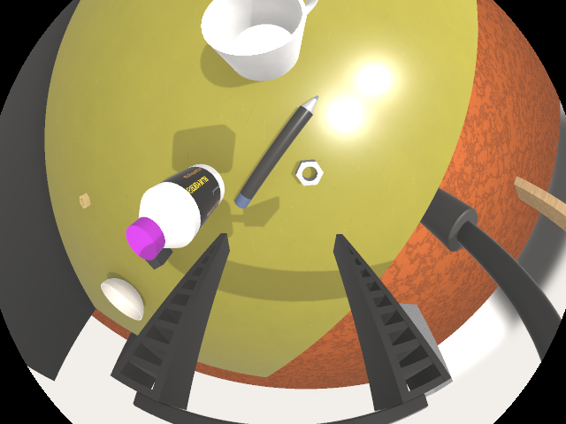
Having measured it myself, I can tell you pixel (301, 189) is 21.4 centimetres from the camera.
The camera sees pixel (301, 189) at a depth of 21.4 centimetres.
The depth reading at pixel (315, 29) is 13.1 centimetres.
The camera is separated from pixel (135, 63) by 13.4 centimetres.
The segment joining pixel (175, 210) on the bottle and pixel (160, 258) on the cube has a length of 16.3 centimetres.
